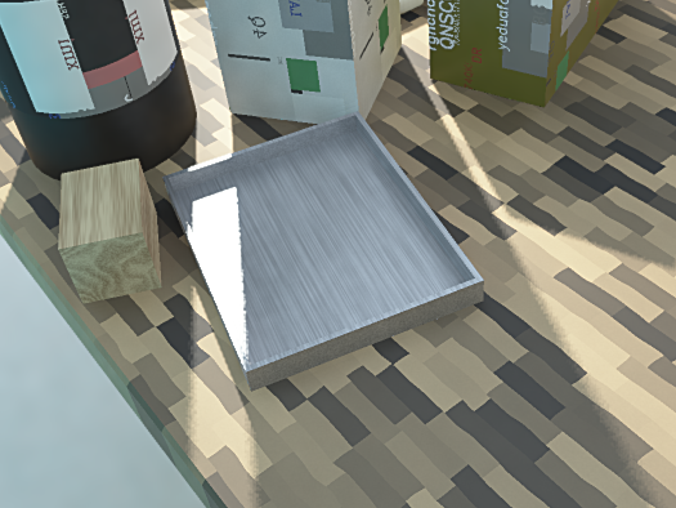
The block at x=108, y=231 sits 14.3 in from the camera.
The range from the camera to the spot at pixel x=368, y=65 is 17.3 in.
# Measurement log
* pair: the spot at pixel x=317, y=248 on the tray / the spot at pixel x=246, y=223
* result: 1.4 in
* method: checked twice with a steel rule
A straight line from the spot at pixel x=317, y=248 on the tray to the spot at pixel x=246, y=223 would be 1.4 in long.
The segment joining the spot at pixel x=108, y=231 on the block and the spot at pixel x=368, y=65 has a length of 5.9 in.
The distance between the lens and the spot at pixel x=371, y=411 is 12.5 in.
